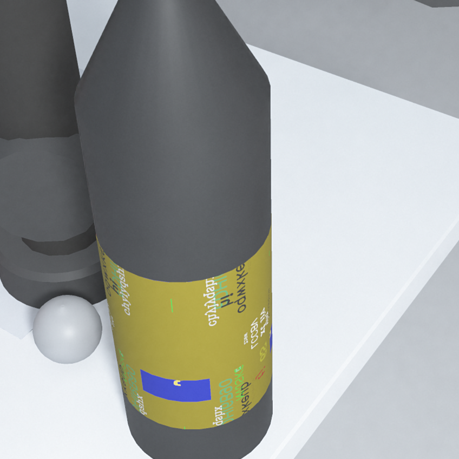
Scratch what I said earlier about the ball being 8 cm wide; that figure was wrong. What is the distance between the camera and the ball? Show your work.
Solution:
Physical span ≈ 4.2 cm
Opposite edges: (32, 329), (102, 329)
Apparent span = 102 − 32 = 70 px
Focal length ≈ 1020 px
Depth = focal length × physical span ÷ apparent span = 1020 × 4.2 ÷ 70 = 61.2 cm
